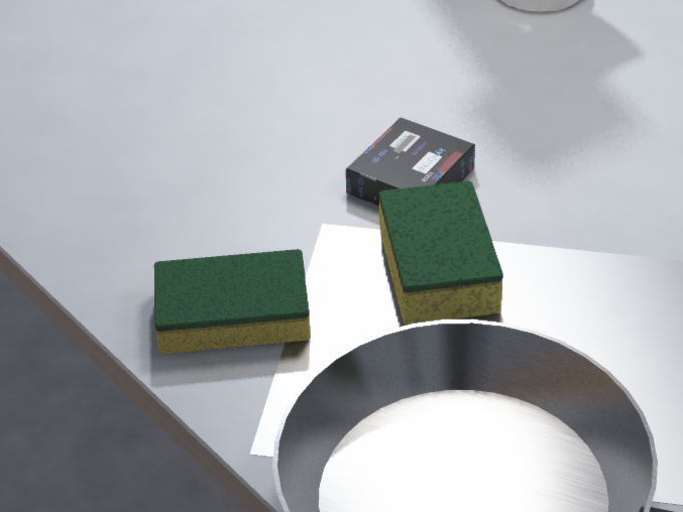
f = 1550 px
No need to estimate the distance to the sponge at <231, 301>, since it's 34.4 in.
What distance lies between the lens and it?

34.4 in.

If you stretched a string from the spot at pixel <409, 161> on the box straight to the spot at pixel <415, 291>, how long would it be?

5 in.

